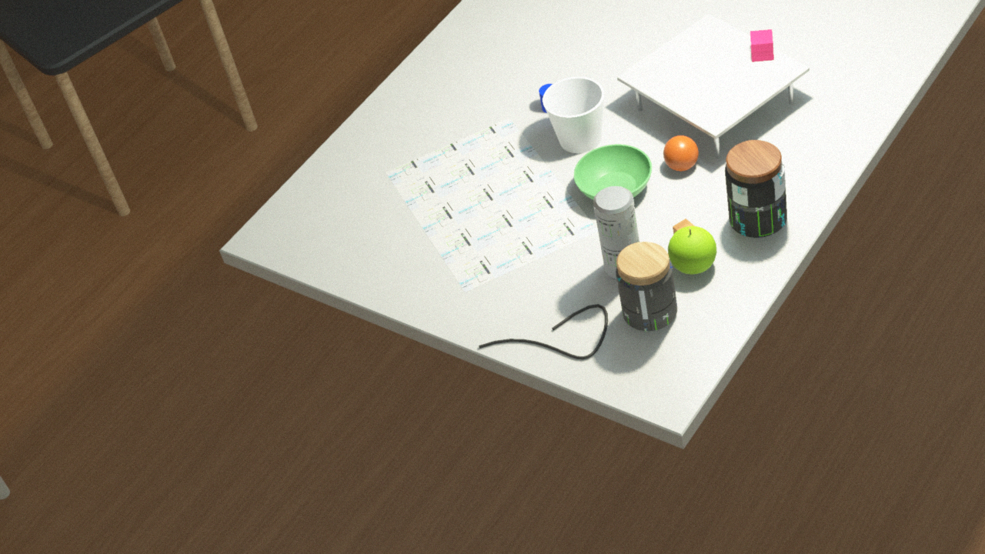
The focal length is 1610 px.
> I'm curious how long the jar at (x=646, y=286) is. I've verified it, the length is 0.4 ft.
0.4 ft
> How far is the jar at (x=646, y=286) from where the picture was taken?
7 ft
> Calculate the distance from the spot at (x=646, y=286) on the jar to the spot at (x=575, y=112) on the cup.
1.5 ft
